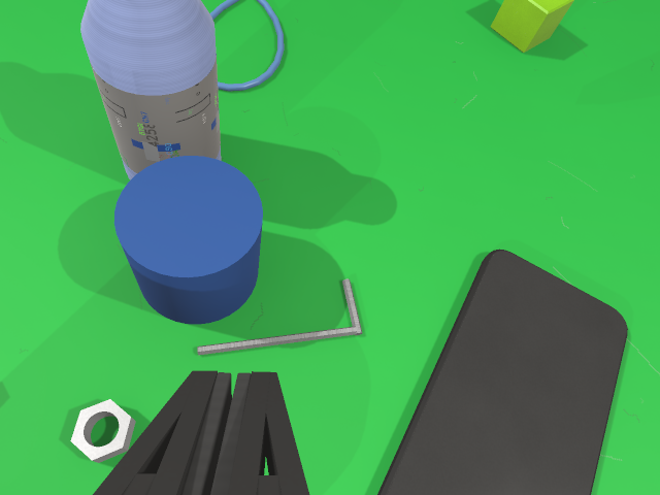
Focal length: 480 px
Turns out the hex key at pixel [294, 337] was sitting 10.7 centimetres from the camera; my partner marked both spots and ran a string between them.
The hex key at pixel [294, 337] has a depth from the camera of 10.7 centimetres.
